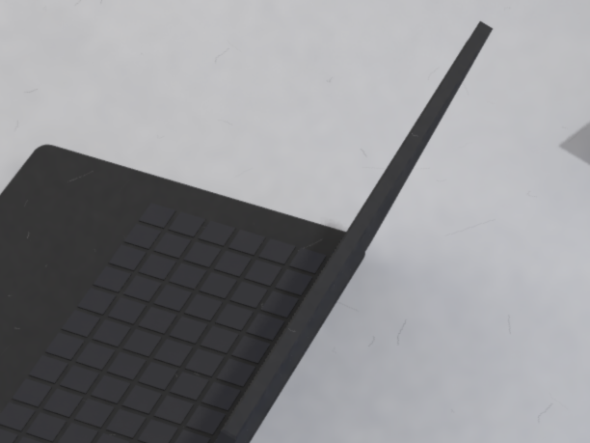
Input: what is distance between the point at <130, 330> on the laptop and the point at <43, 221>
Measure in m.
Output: About 0.1 metres
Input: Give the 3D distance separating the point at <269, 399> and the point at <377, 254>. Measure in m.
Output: About 0.22 metres
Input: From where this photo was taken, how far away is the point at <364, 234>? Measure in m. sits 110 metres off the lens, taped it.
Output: That 110 metres doesn't fit this picture. I'd estimate 1.32 metres.
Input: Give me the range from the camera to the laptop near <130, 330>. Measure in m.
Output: About 1.52 metres
